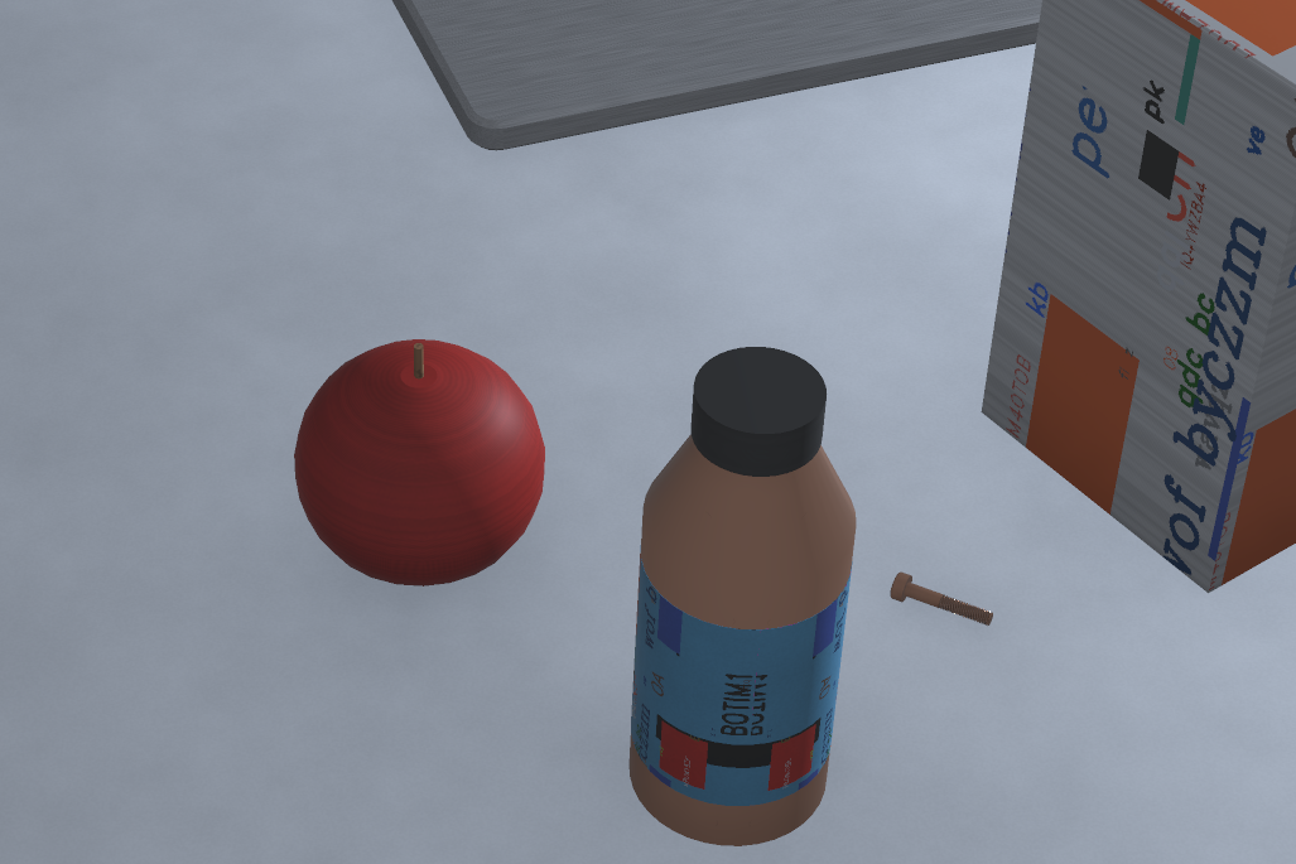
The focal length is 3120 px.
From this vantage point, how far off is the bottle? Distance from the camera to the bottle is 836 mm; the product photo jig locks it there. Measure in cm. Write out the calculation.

Distance = 83.6 cm, as given
There's nothing to calculate: the depth is 83.6 cm.
